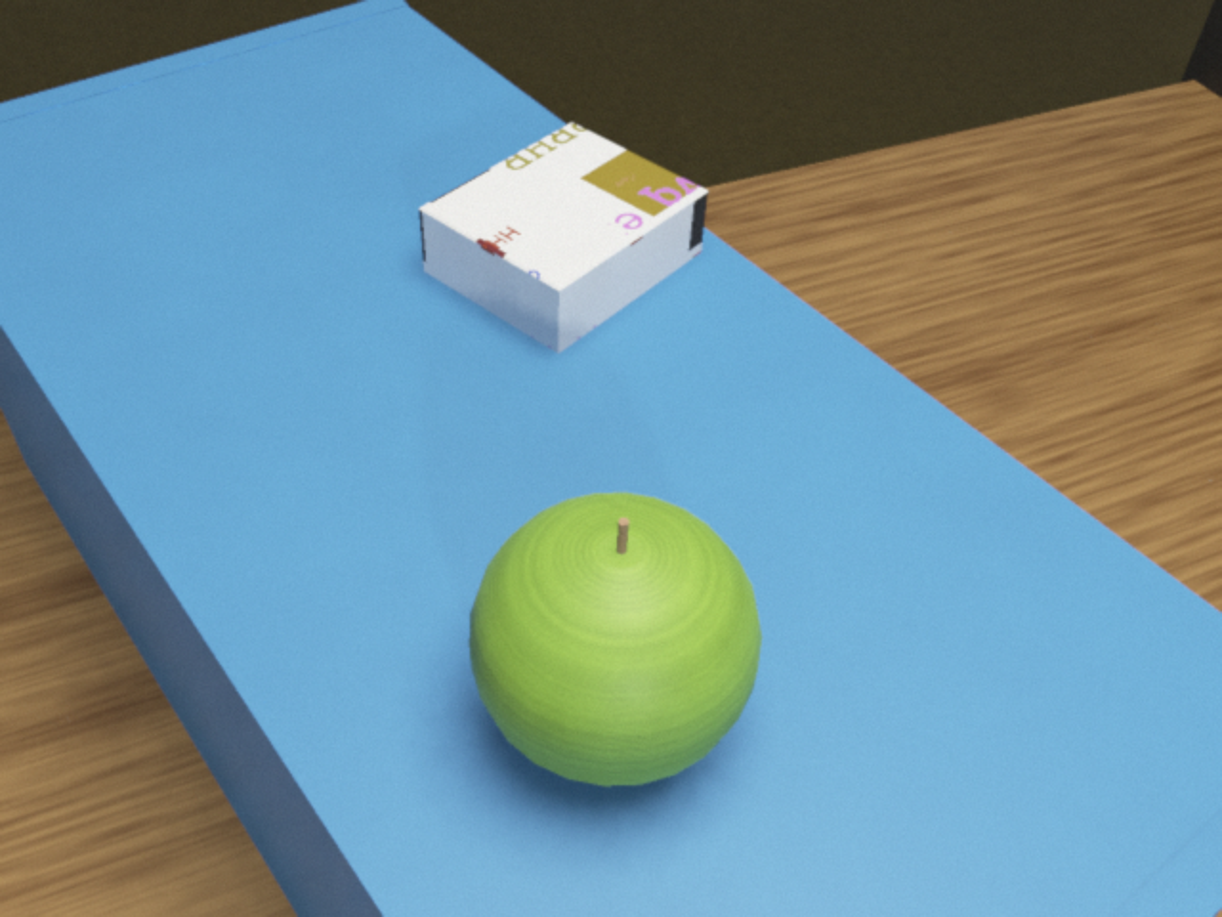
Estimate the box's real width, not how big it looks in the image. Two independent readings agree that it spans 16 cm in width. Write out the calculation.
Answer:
True span = 16.0 cm (your figure)
Answer: 16.0 cm
